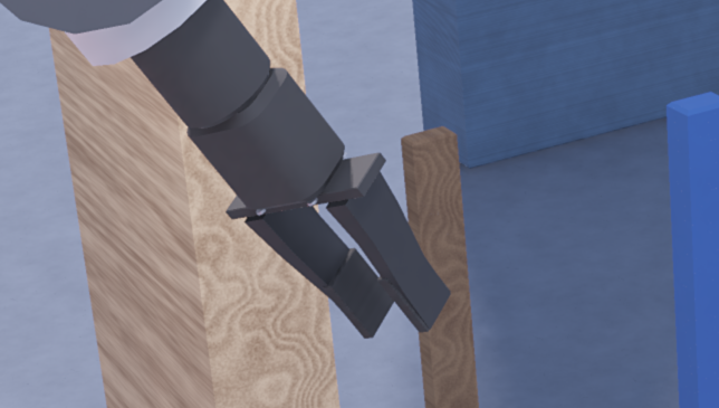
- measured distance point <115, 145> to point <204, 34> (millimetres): 1084
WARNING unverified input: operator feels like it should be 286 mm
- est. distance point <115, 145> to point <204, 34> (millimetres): 1084
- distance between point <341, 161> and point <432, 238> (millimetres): 1695
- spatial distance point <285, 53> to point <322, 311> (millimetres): 240
